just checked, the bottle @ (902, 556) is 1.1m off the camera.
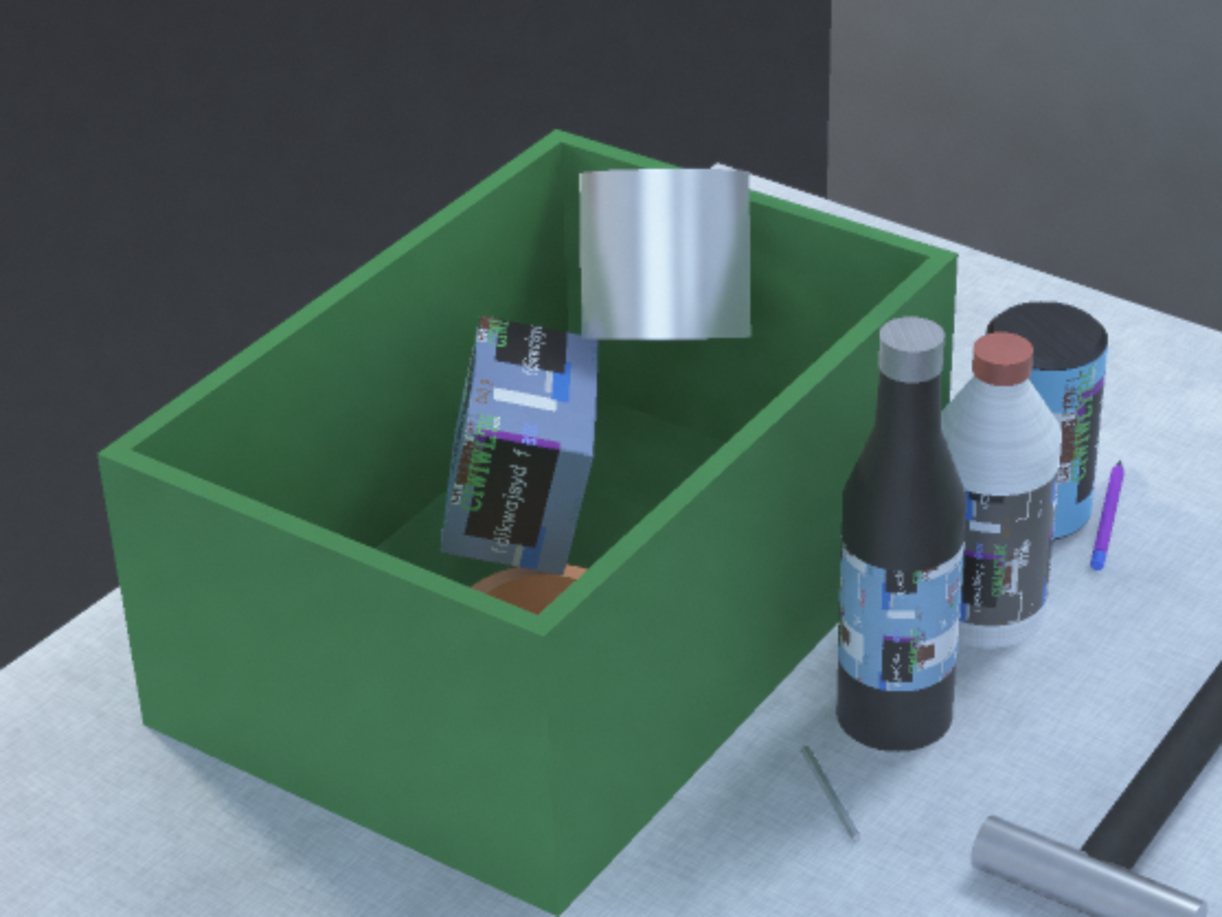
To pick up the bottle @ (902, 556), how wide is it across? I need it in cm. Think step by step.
Depth ≈ 110.0 cm (from the question)
Edges: (843, 532), (964, 538)
Size in pixels = √((964 - 843)² + (538 - 532)²) = 121 px
Focal length ≈ 2700 px
Physical size = depth × size in pixels / focal length = 110.0 × 121 / 2700 = 4.9 cm
